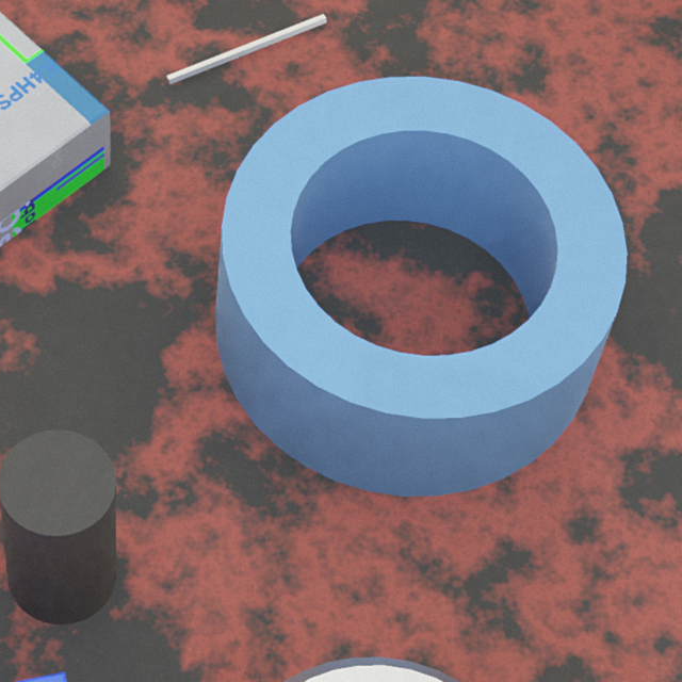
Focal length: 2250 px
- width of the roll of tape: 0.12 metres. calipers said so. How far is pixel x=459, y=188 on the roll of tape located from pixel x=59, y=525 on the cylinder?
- Straight line: 0.19 metres.
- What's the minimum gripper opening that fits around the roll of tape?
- The answer is 0.12 metres.
